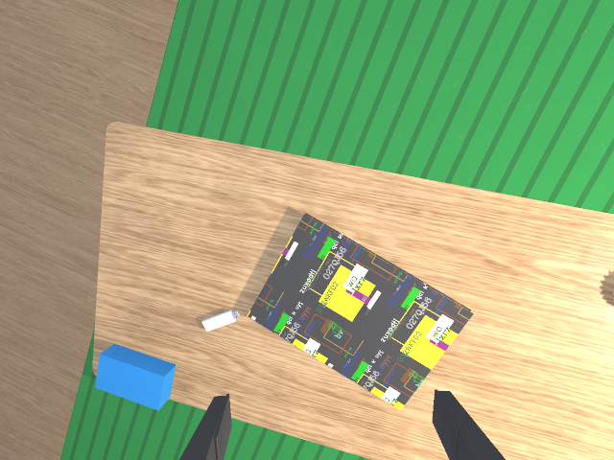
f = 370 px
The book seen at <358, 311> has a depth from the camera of 370 mm.
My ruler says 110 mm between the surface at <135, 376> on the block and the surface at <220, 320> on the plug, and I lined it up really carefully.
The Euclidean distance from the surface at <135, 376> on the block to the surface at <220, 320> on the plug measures 110 mm.
